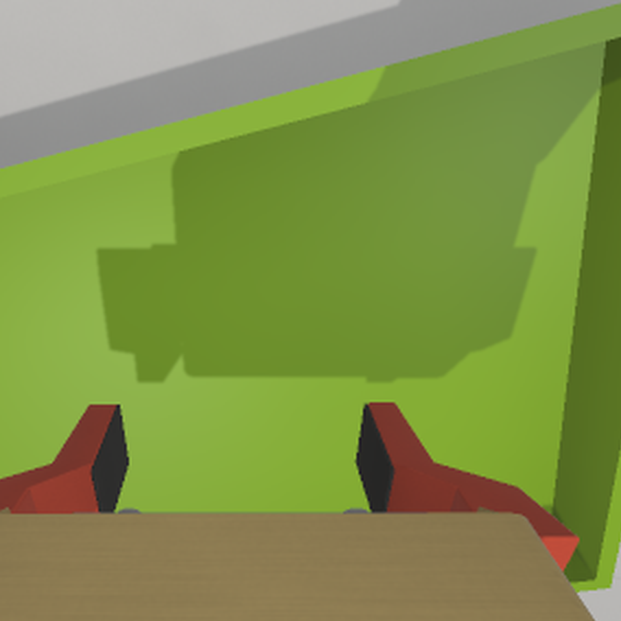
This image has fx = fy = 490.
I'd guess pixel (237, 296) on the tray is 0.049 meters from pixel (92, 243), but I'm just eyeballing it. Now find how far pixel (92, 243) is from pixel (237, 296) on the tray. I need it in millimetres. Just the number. 42
